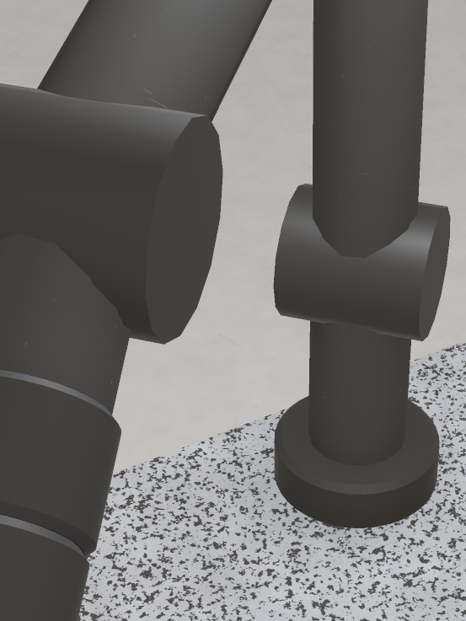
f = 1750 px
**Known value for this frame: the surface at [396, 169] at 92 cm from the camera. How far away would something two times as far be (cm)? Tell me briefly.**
That comes to 184cm.

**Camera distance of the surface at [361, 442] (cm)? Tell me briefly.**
103.1cm from the camera.

